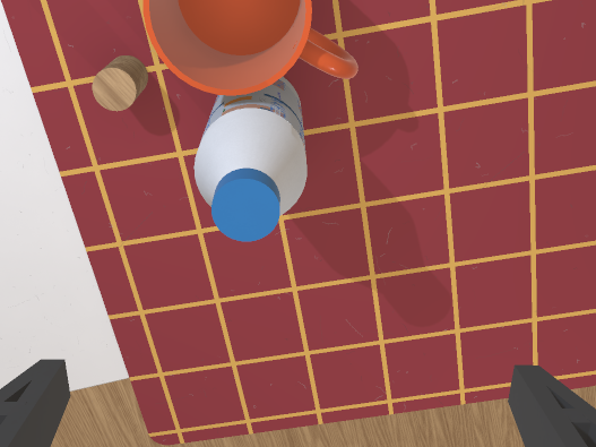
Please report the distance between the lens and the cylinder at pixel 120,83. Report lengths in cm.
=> 38.7
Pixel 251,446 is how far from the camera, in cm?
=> 158
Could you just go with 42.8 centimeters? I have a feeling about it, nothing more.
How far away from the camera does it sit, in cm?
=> 158
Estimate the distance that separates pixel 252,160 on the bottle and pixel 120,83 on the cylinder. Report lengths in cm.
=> 12.9
